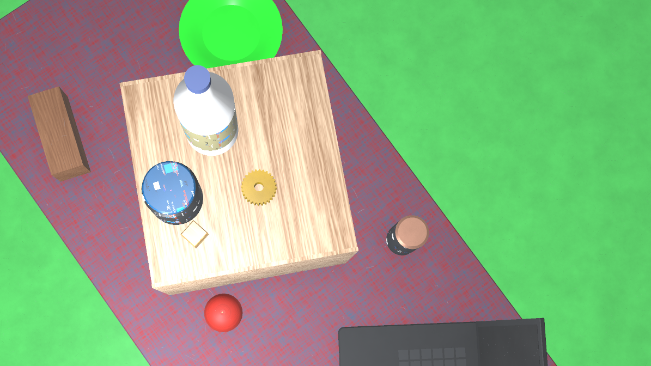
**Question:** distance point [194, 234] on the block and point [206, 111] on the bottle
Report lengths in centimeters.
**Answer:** 24

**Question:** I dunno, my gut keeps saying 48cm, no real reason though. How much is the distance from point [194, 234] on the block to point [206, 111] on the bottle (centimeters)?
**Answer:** 24

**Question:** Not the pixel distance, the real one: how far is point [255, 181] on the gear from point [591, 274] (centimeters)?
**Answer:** 127

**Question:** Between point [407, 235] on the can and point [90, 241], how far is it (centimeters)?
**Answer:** 53

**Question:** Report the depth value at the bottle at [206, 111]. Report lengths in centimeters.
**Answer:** 125

